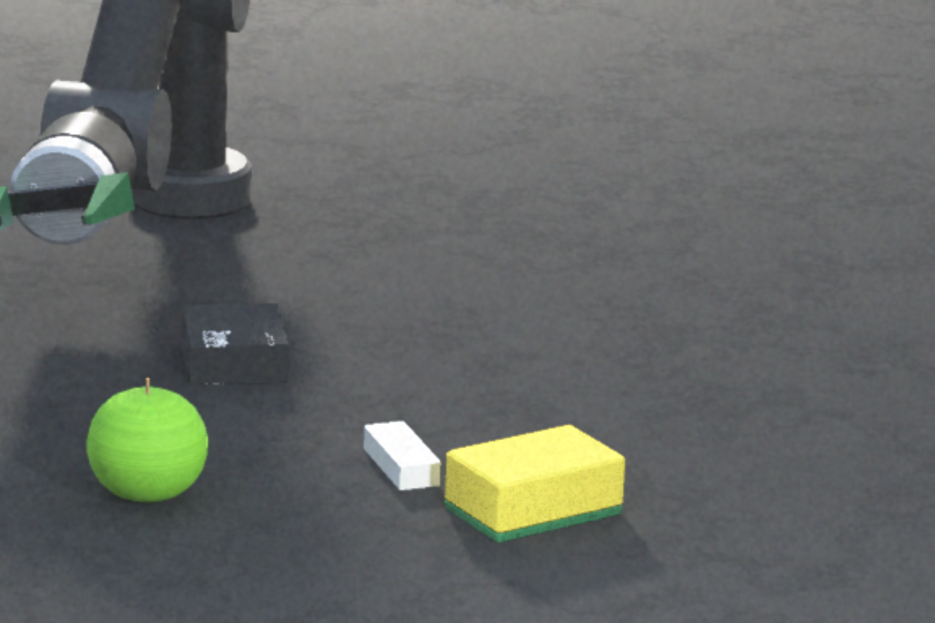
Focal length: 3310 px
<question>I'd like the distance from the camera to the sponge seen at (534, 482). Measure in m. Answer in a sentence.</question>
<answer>The z-distance from the camera to the sponge seen at (534, 482) is 2.08 meters.</answer>
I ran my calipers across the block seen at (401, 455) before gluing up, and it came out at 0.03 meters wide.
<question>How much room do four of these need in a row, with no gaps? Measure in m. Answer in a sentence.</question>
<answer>That would be 0.12 meters.</answer>
